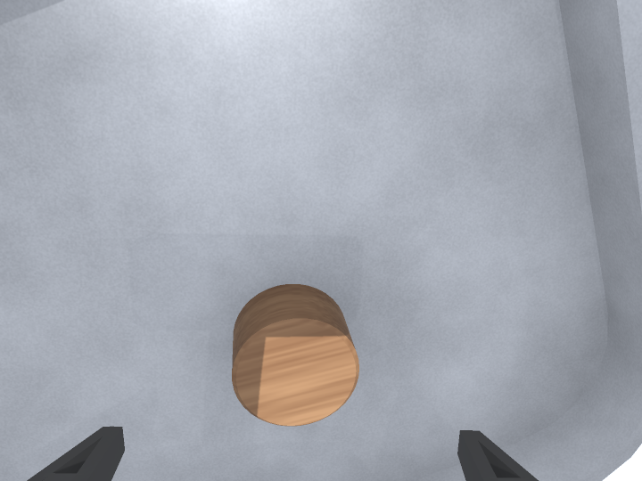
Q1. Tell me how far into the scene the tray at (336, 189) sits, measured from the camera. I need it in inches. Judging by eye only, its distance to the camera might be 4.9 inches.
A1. That's 6.4 inches.

